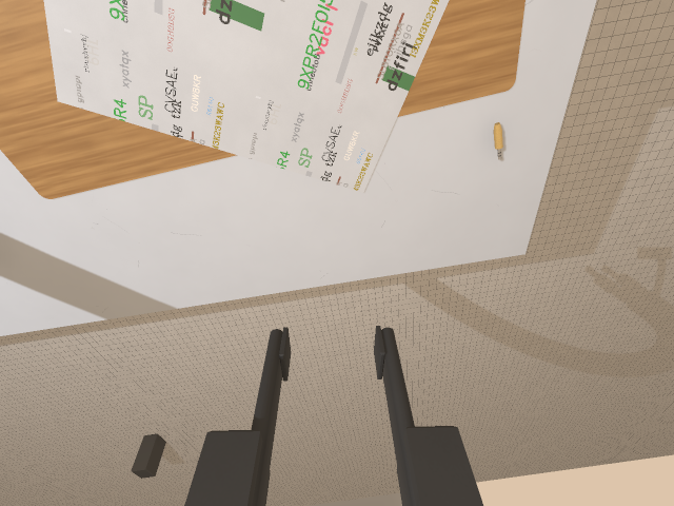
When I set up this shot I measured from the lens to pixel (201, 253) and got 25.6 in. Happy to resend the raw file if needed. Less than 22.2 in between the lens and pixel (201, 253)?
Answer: no
